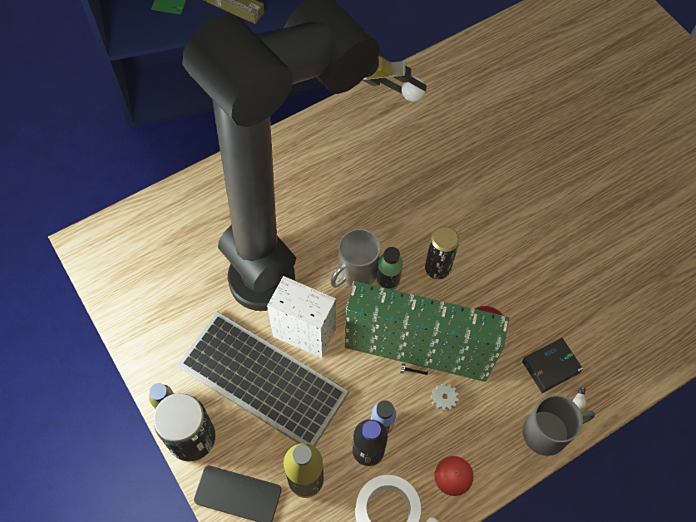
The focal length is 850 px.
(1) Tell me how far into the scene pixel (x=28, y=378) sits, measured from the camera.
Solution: 2.25 m.
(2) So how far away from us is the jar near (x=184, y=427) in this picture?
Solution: 1.41 m.
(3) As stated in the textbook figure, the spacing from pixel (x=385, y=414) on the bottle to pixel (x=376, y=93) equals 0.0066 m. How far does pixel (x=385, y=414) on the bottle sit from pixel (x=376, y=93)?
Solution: Roughly 0.76 m. The 0.0066 m figure must have the wrong number or unit.
